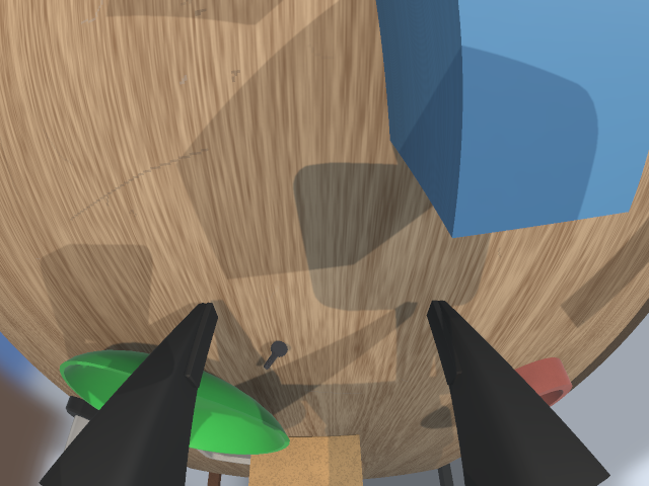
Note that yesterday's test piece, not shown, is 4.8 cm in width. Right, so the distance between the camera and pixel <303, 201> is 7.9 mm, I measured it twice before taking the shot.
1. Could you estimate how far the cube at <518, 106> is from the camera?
2.5 cm
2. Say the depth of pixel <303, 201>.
It looks closer to 7.9 cm, so I'd double-check that 7.9 mm.
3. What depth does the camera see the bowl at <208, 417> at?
17.7 cm
